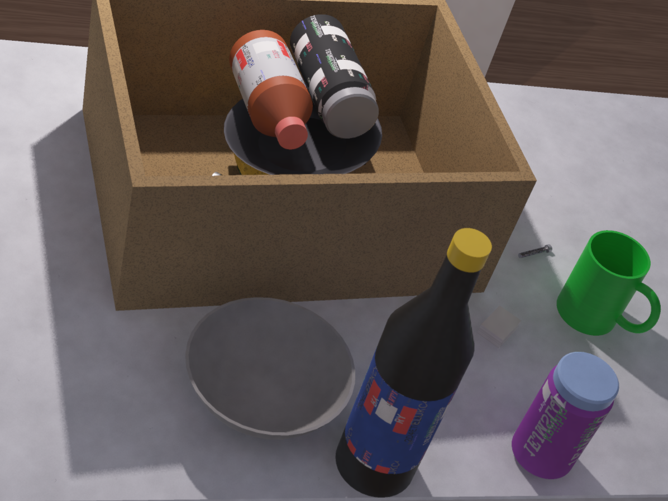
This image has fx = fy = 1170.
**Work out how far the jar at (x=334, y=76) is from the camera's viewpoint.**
about 1183 mm

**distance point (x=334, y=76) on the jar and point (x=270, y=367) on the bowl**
about 301 mm

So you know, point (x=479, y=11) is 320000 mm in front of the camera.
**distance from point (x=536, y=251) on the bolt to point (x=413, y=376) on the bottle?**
about 437 mm

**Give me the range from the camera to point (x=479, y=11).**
I think there's been a mix-up: it looks like 2525 mm, not 320000 mm.

